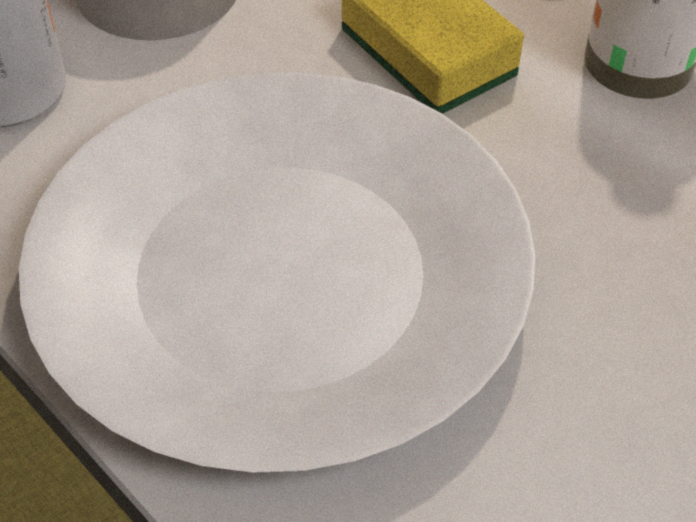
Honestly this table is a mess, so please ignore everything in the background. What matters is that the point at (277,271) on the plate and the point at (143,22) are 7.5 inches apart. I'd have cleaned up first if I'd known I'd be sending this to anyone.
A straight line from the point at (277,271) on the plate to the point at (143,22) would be 7.5 inches long.
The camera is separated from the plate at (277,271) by 21.4 inches.
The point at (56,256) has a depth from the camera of 20.9 inches.
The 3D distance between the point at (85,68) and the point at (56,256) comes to 6 inches.
